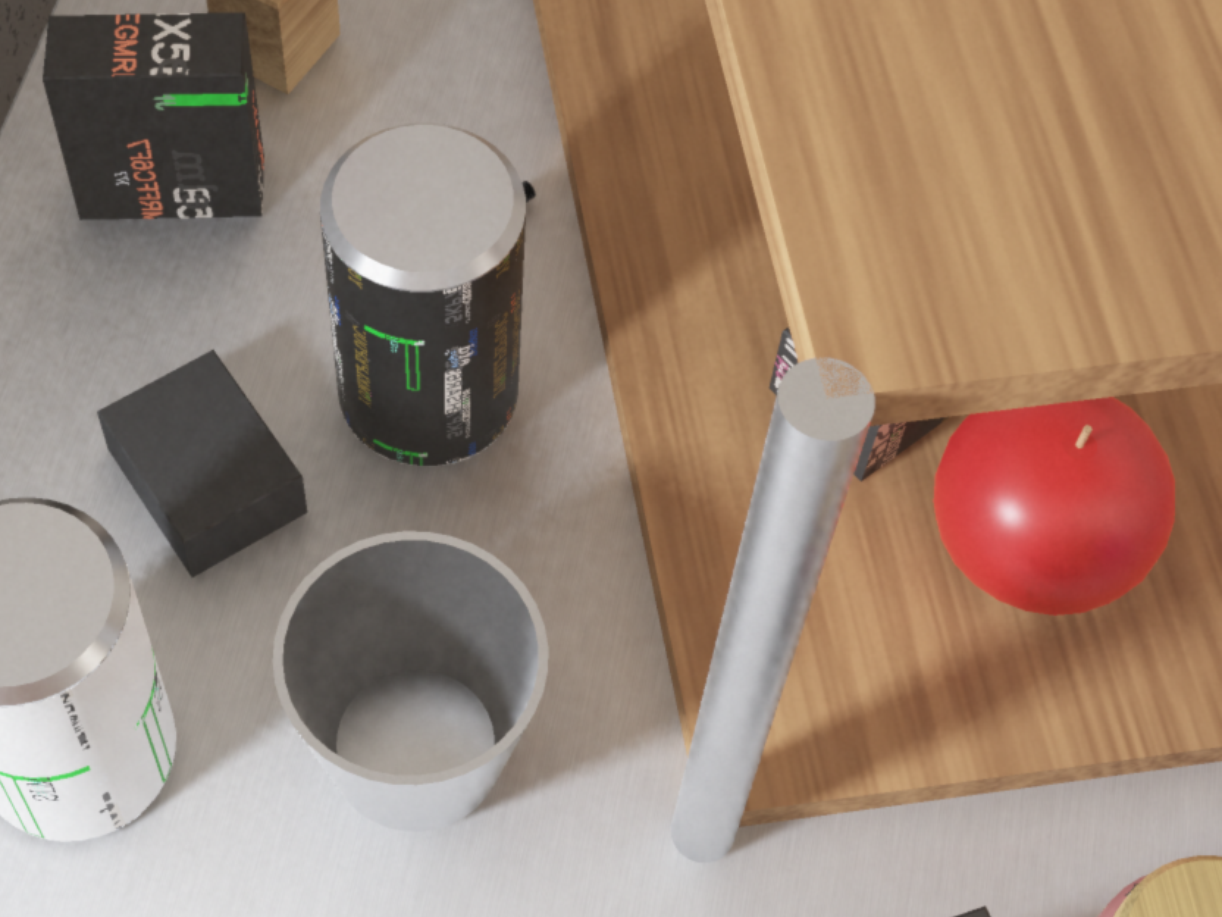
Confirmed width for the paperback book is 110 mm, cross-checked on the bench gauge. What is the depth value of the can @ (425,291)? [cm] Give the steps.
Physical size: about 6.4 cm
Opposite edges: (328, 295), (522, 295)
Size in the image = 522 - 328 = 194 px
Focal length: about 2130 px
Depth = focal length * physical size / size in the image = 2130 * 6.4 / 194 = 70.3 cm
